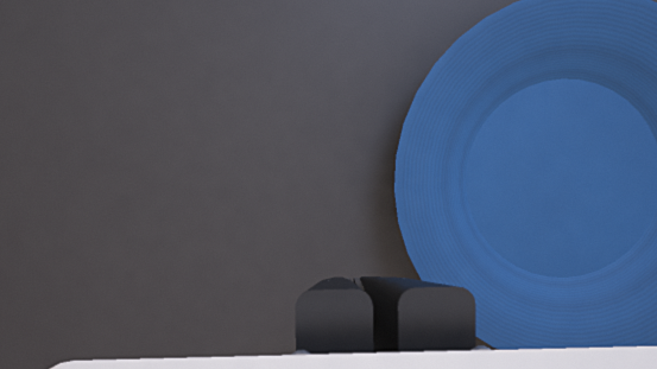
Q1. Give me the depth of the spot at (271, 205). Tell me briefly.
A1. About 18.3cm.

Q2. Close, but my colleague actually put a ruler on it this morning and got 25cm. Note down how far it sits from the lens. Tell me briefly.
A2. From what you told me, 25cm.

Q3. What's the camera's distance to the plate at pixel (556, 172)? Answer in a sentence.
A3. The camera is 25.6cm from the plate at pixel (556, 172).

